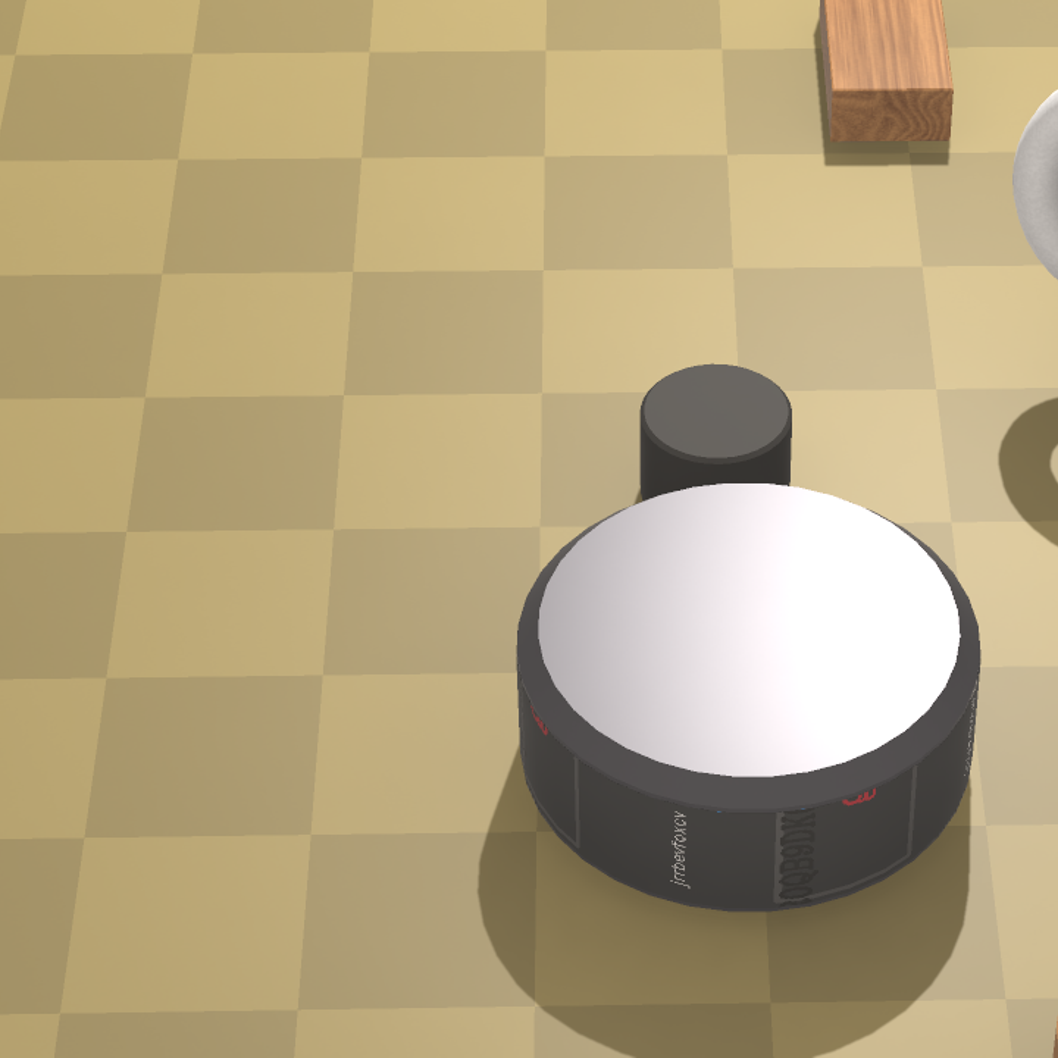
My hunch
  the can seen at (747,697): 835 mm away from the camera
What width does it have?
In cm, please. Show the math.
Distance from the camera ≈ 64.1 cm
Endpoints: (517, 697), (976, 697)
Apparent size = 976 - 517 = 459 px
Focal length ≈ 3560 px
Actual size = distance from the camera × apparent size / focal length = 64.1 × 459 / 3560 = 8.3 cm
